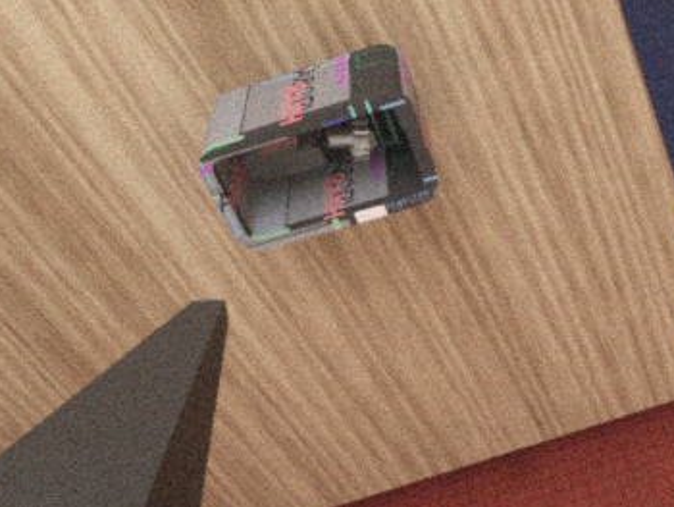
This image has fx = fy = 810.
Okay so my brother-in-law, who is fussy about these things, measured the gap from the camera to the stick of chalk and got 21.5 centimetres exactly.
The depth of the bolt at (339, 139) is 44 centimetres.
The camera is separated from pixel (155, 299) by 54.6 centimetres.
